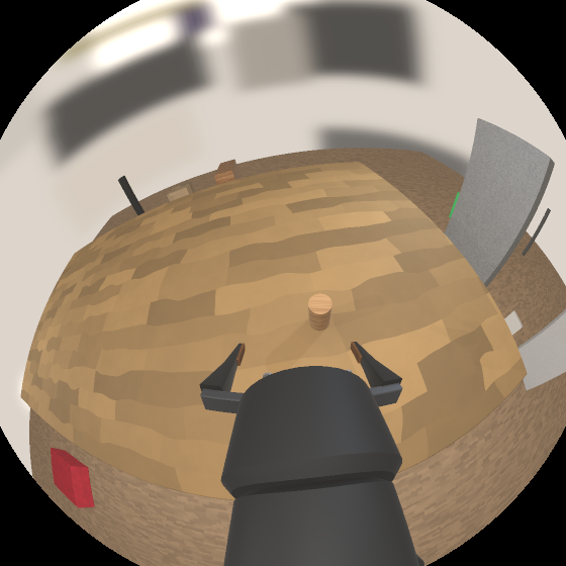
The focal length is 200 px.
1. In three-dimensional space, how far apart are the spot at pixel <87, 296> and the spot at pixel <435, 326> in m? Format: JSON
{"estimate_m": 0.872}
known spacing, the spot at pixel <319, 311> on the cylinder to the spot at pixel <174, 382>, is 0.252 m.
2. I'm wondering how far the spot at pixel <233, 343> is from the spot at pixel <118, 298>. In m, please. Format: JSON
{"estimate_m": 0.376}
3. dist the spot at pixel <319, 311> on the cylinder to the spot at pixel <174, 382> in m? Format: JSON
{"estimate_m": 0.252}
